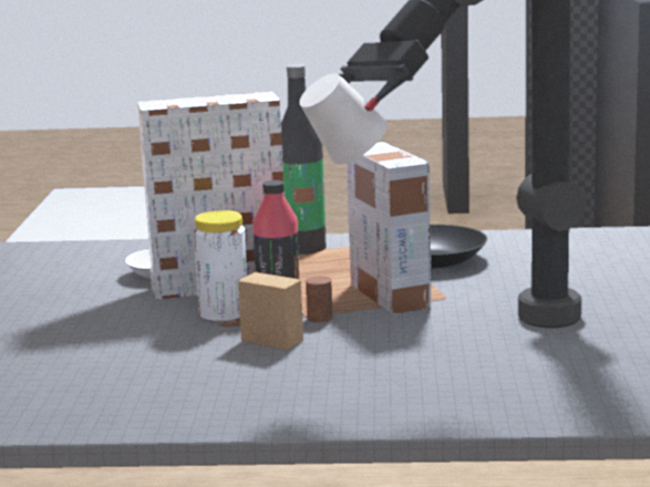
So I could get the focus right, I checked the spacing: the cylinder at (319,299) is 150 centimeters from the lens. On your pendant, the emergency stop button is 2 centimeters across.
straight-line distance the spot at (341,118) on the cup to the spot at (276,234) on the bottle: 25 centimeters
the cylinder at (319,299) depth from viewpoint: 150 centimeters
